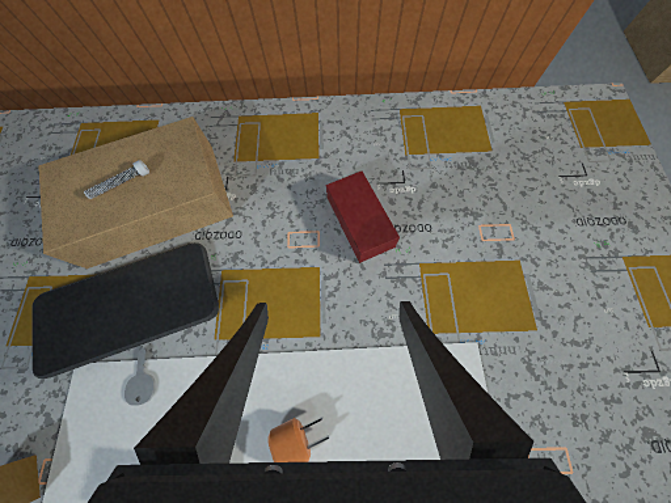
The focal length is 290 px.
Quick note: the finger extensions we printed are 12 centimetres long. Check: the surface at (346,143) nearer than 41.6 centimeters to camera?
yep
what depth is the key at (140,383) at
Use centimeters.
23.6
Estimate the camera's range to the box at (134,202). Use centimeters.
24.8
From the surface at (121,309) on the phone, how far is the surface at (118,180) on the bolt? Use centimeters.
11
